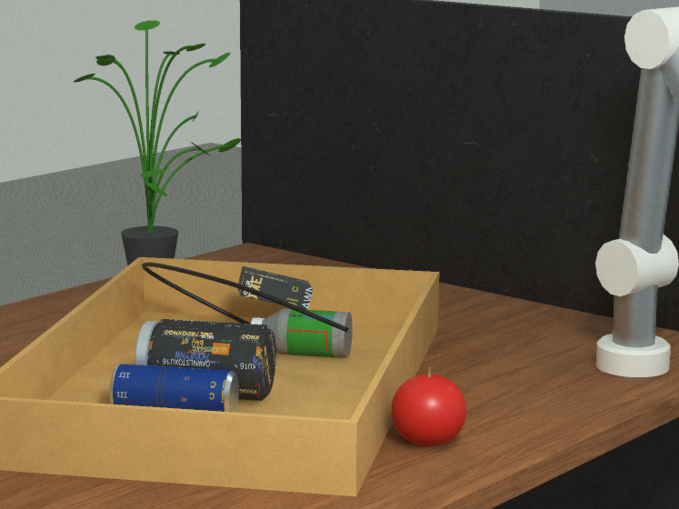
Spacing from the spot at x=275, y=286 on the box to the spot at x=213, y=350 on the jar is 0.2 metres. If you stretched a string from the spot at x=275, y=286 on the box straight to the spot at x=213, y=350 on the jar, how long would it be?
0.2 metres
